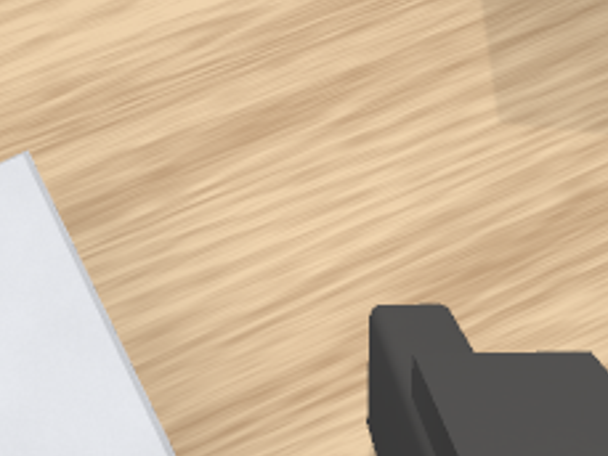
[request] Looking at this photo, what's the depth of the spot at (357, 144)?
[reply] 21.9 cm
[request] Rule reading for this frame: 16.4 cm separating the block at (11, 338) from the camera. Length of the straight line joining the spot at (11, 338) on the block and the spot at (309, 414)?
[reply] 6.1 cm
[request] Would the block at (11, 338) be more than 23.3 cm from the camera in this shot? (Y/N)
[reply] N
